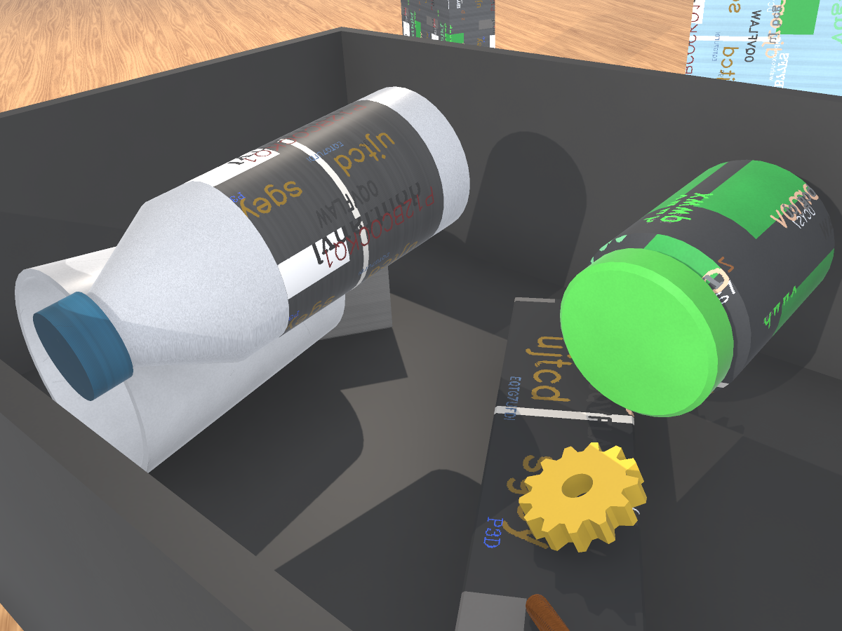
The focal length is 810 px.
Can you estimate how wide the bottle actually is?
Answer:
56 mm
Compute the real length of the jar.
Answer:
108 mm
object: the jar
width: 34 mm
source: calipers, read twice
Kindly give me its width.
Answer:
34 mm
